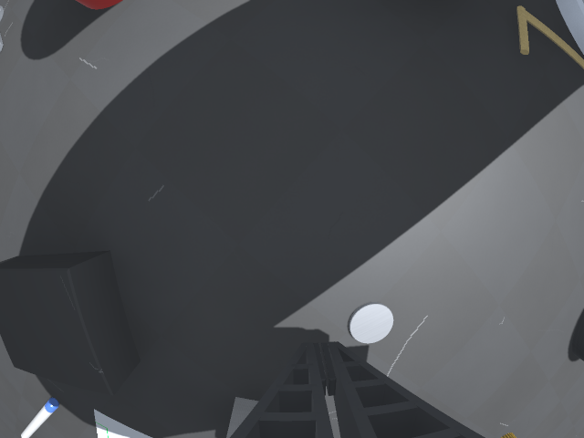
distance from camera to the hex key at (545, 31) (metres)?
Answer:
Somewhere near 0.085 m.
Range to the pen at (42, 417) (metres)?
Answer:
I'd estimate 0.106 m.
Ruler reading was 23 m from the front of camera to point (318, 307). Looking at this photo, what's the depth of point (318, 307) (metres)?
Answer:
It looks closer to 0.103 m, so I'd double-check that 23 m.
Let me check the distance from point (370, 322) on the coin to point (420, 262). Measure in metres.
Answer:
That's roughly 0.03 m.
